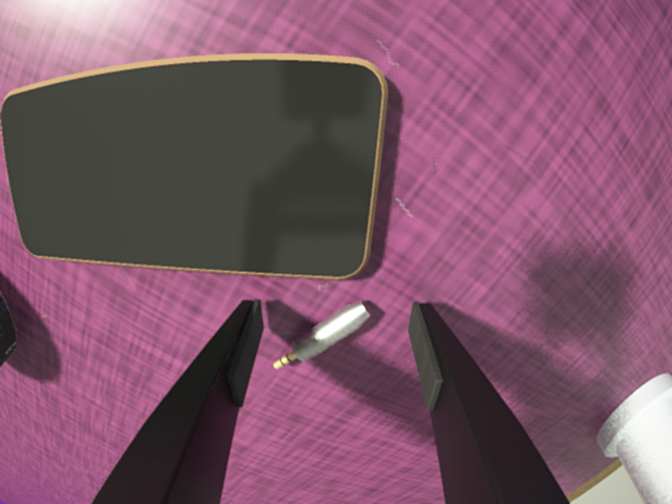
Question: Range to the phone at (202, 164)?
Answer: 97 millimeters

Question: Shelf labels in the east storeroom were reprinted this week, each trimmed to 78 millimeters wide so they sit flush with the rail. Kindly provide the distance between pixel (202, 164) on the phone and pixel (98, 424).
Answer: 201 millimeters

